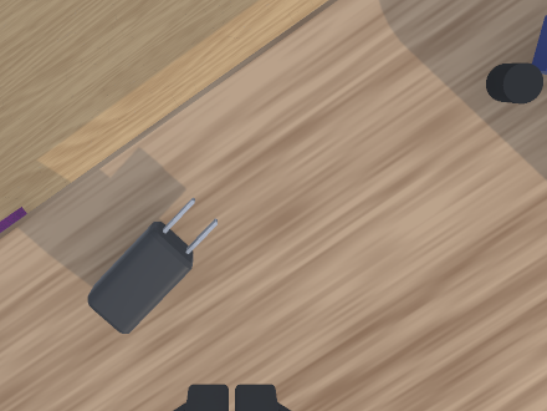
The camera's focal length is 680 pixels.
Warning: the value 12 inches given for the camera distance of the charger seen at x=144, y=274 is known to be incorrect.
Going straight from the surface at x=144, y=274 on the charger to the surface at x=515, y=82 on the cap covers 6.4 inches.
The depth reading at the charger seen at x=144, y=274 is 10.4 inches.
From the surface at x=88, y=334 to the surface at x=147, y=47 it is 30.4 inches.
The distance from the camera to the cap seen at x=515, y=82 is 10.5 inches.
